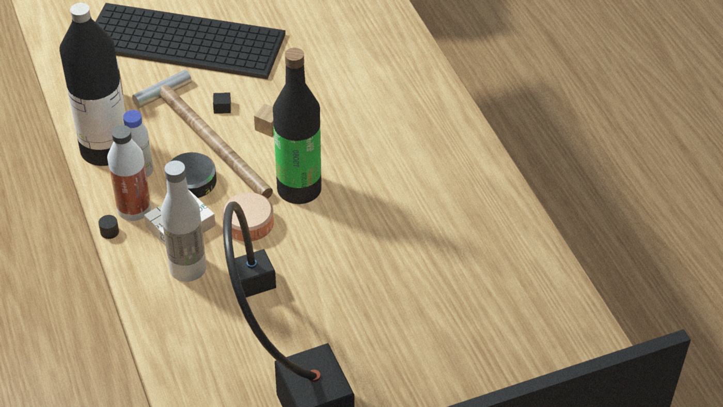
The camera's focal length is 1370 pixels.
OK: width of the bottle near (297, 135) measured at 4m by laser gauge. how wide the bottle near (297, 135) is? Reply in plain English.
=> It looks closer to 0.07m, so I'd double-check that 4m.
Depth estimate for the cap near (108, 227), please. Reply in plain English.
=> The camera is 2.23m from the cap near (108, 227).
